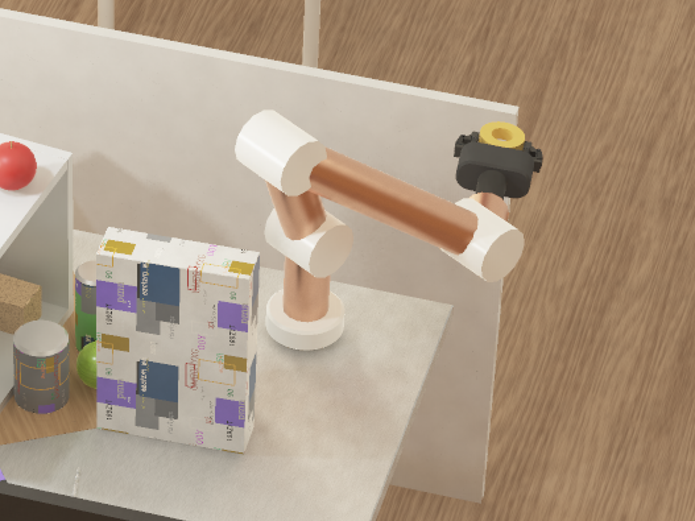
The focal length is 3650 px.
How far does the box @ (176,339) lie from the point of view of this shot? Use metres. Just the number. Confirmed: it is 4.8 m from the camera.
4.8
